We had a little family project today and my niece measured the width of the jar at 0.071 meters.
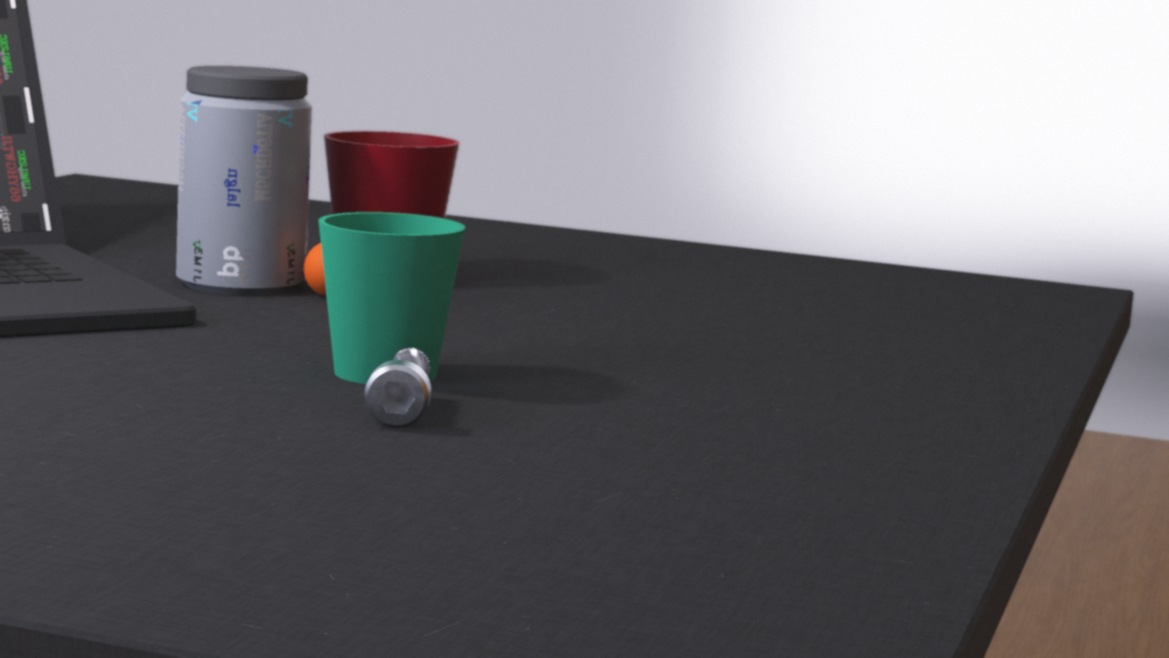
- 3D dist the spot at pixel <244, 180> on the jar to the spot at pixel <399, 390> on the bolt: 0.294 meters
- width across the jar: 0.071 meters
